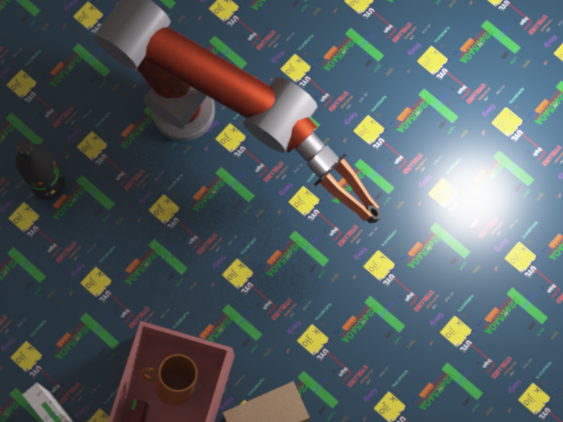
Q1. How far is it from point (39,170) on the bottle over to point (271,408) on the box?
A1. A straight line from point (39,170) on the bottle to point (271,408) on the box would be 2ft long.

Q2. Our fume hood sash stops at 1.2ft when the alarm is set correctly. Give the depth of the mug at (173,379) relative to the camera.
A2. The scene depth at the mug at (173,379) is 10ft.

